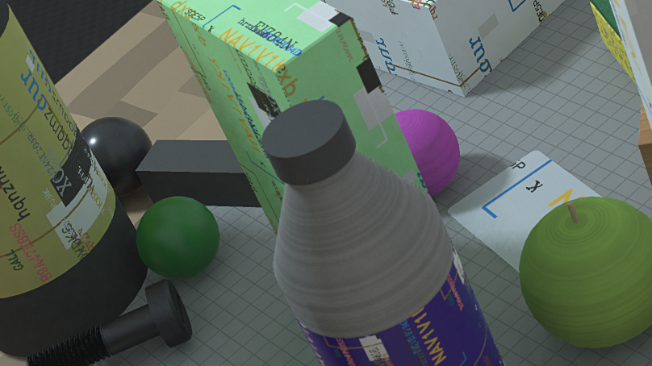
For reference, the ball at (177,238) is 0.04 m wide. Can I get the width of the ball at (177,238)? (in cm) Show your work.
True size ≈ 4.0 cm (given)
Answer: 4.0 cm
